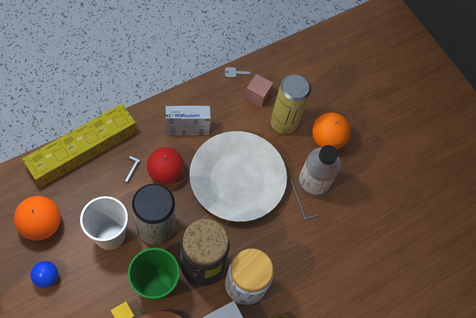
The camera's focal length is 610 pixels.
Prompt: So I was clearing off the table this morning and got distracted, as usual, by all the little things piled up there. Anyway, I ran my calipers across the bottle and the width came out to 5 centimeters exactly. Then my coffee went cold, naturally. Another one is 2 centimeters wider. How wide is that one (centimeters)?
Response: 7 centimeters

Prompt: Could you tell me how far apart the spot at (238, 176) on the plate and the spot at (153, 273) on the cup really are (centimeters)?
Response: Roughly 20.5 centimeters

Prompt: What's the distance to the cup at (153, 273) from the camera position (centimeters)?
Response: Roughly 90.5 centimeters

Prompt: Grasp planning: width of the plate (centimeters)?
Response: Roughly 15.4 centimeters

